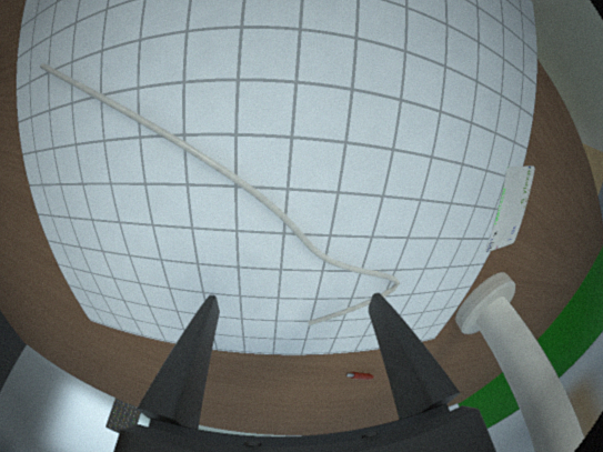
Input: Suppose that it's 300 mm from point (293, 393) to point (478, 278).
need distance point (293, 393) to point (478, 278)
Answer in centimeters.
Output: 30 cm
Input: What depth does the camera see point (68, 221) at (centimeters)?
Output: About 12.8 cm
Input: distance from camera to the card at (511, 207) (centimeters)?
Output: About 16 cm
